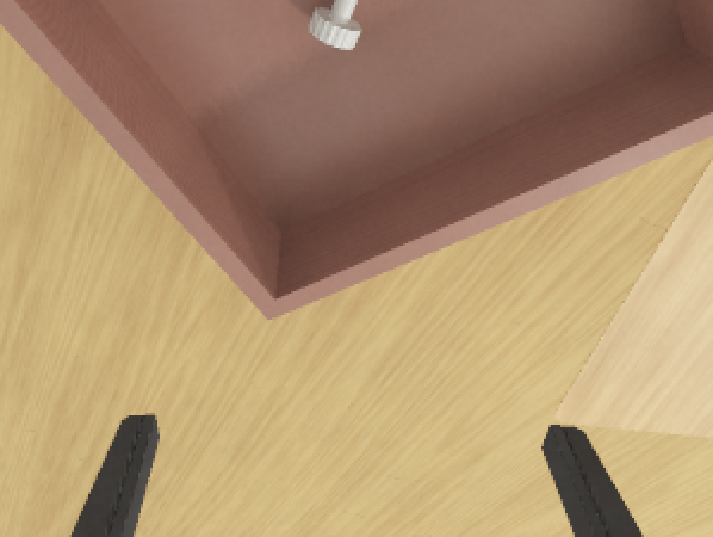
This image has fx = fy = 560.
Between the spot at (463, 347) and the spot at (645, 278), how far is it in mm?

78 millimeters

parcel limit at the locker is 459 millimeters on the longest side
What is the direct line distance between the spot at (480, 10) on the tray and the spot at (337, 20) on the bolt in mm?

43 millimeters

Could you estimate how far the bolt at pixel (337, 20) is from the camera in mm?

150 millimeters

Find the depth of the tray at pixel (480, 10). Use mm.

161 millimeters

